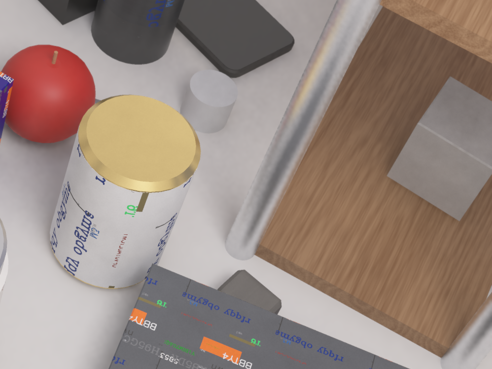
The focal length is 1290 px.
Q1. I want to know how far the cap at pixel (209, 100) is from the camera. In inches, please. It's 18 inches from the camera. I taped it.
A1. 18 inches.

